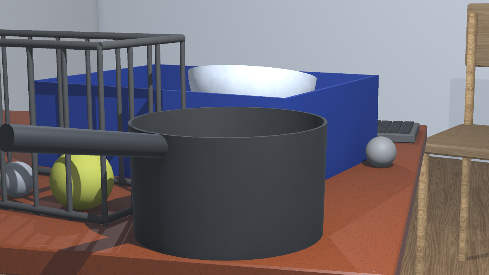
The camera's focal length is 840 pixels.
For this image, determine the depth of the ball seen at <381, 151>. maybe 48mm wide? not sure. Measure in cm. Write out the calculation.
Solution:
True span ≈ 4.2 cm
Edge pixels: (365, 151), (396, 151)
Span in pixels = 396 - 365 = 31 px
Depth = focal length × true span / span in pixels = 840 × 4.2 / 31 = 113.8 cm
